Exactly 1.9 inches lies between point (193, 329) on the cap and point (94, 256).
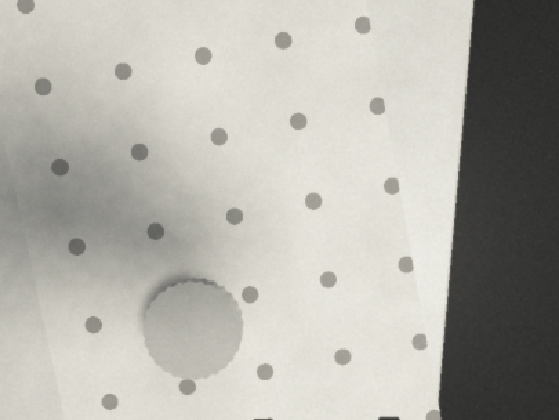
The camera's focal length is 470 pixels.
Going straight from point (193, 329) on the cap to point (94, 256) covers 1.9 inches.
